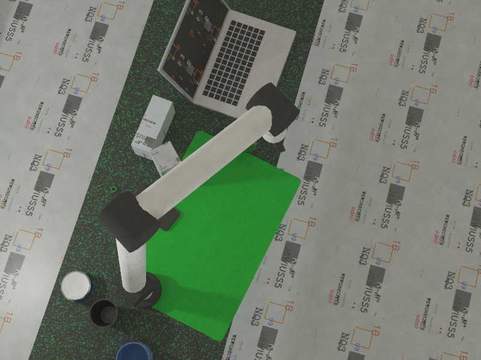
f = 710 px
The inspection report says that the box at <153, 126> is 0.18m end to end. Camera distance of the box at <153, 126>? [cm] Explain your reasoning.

Physical size ~ 18.0 cm (given)
Endpoints: (141, 155), (166, 99)
Apparent size = sqrt((166 - 141)**2 + (155 - 99)**2) = 61 px
Depth = focal length * physical size / apparent size = 710 * 18.0 / 61 = 209.5 cm
